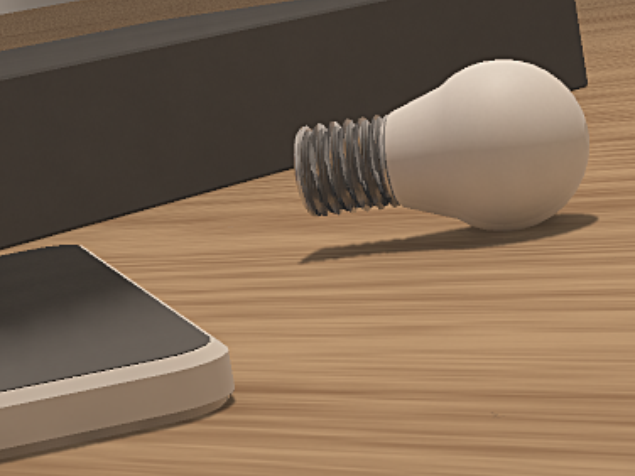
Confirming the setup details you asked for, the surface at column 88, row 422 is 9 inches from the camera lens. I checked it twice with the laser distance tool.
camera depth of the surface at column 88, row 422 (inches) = 9
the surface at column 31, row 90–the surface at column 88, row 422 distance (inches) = 8
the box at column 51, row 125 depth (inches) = 17
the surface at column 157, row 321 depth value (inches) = 10
